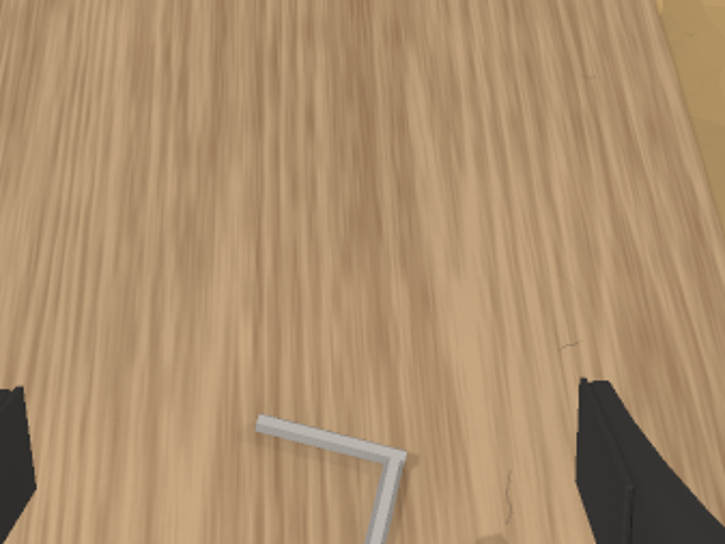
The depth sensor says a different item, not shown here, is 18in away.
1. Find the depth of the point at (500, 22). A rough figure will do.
11in
